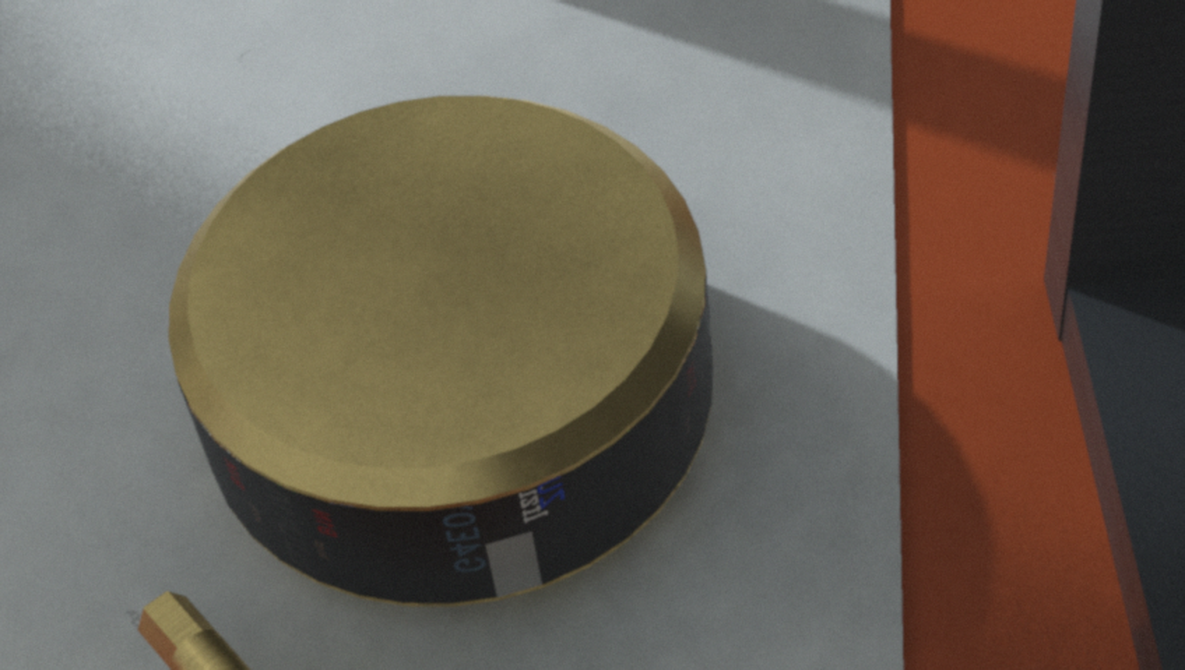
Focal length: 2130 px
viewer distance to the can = 0.322 metres
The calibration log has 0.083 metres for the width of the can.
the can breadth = 0.083 metres
